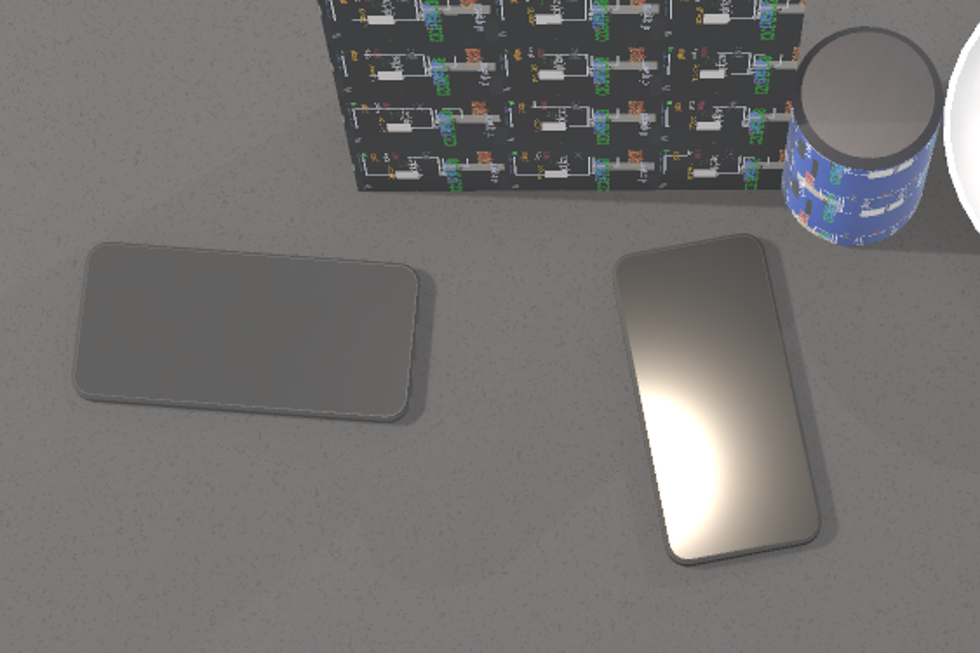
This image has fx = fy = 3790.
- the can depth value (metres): 1.64
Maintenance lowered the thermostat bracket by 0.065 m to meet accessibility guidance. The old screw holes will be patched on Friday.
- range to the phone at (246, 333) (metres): 1.73
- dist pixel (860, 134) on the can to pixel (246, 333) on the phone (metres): 0.3
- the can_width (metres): 0.06
